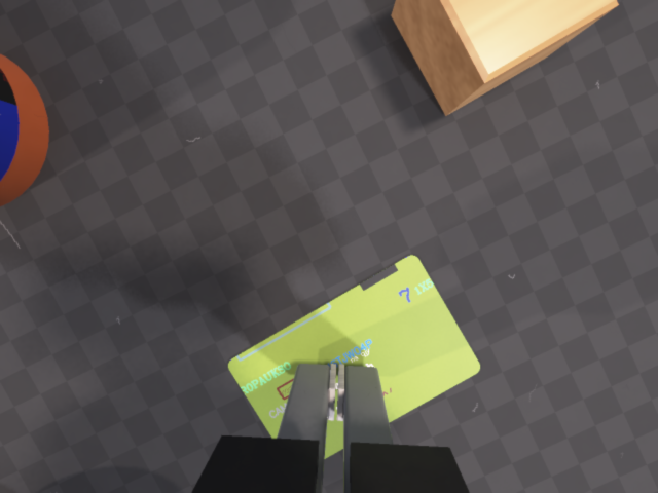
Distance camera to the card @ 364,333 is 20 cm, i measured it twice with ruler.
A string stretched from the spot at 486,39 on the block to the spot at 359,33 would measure 7 cm.
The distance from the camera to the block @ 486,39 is 13.9 cm.
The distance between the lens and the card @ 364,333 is 20 cm.
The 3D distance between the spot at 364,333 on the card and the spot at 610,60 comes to 17.2 cm.
